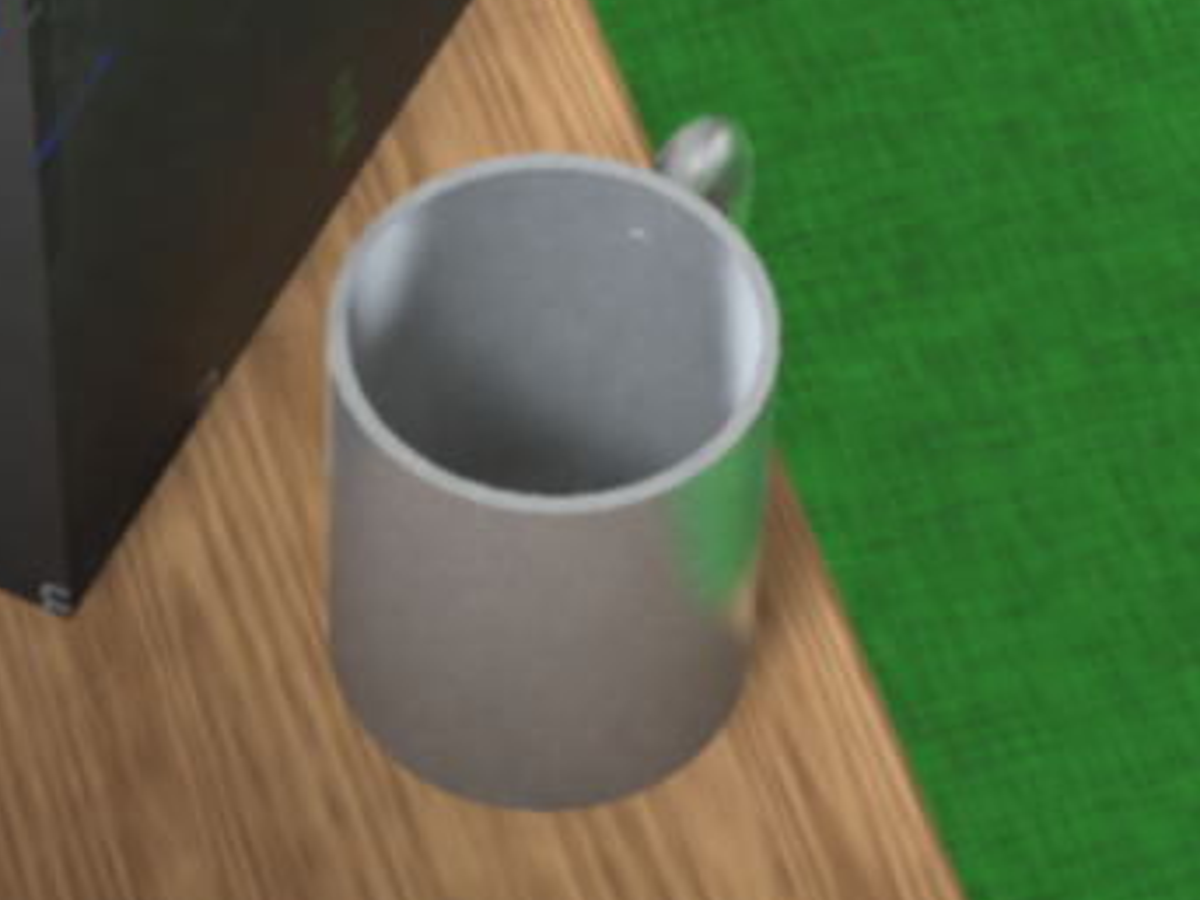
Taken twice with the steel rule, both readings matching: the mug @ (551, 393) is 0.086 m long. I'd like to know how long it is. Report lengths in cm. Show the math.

Actual size = 8.6 cm (as stated)
There's nothing to calculate: the length is 8.6 cm.
